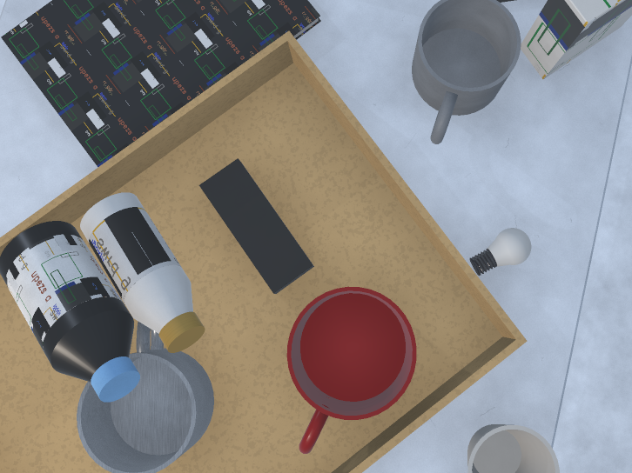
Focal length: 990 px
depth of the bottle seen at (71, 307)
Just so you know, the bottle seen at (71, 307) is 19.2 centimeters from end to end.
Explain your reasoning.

Actual span ≈ 19.2 cm (from the question)
Edge pixels: (27, 228), (123, 396)
Span in pixels = √((123 - 27)² + (396 - 228)²) = 193 px
Distance = focal length × actual span / span in pixels = 990 × 19.2 / 193 = 98.5 cm
